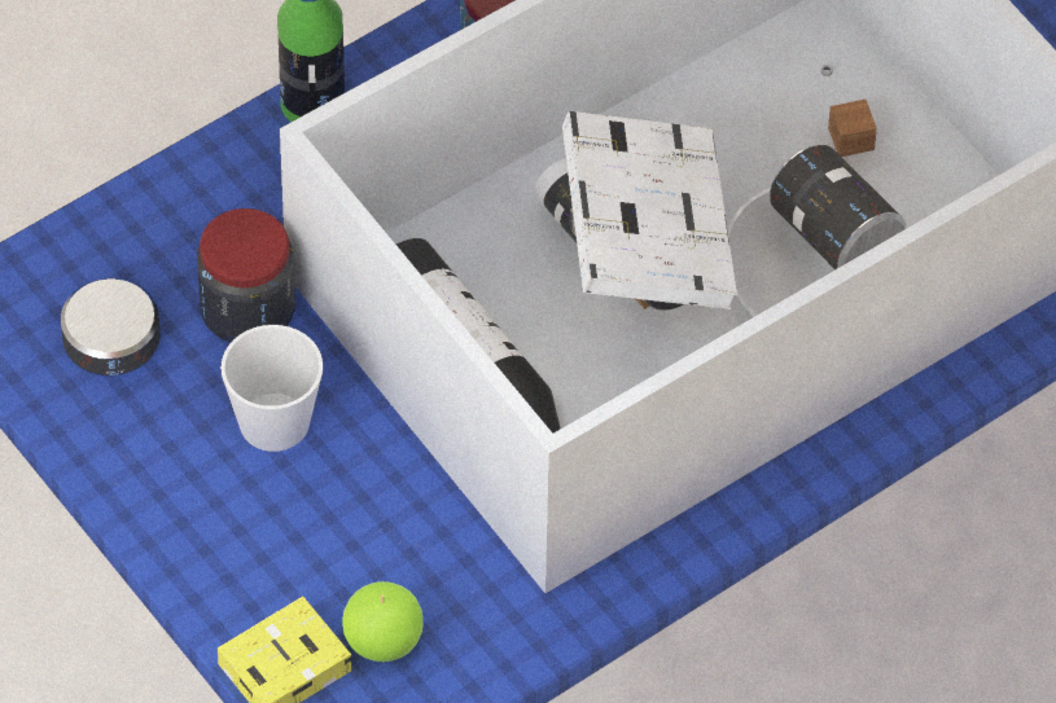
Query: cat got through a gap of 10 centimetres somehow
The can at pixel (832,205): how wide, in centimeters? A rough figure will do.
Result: 7
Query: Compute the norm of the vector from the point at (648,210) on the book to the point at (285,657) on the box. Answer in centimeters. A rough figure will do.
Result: 49
